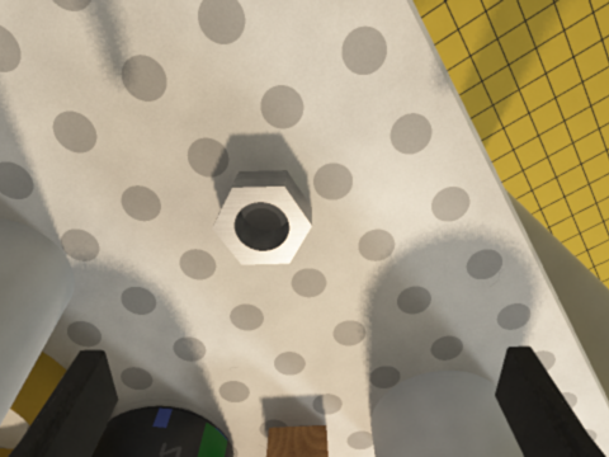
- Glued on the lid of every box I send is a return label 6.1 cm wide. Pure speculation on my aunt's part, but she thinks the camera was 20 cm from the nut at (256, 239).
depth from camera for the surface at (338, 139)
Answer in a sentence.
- The depth is 16.4 cm.
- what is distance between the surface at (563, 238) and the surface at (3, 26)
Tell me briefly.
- Around 119.5 cm.
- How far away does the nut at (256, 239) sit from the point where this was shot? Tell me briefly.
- Roughly 17.5 cm.
